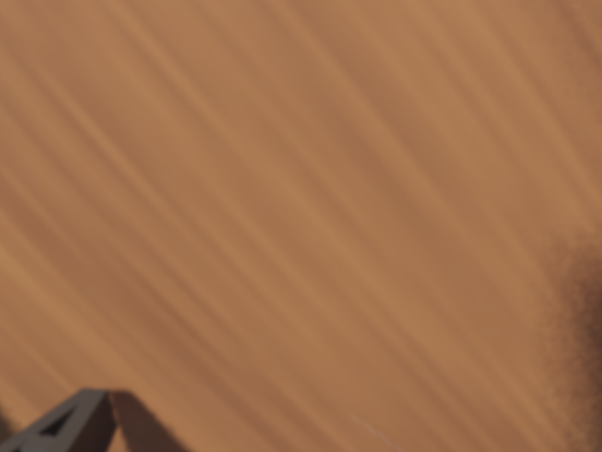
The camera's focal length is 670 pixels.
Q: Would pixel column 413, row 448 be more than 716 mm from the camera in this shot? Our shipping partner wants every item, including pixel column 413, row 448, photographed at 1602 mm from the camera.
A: No.
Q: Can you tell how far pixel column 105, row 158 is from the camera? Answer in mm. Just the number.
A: 91
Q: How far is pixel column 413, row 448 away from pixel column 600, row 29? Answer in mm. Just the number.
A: 70
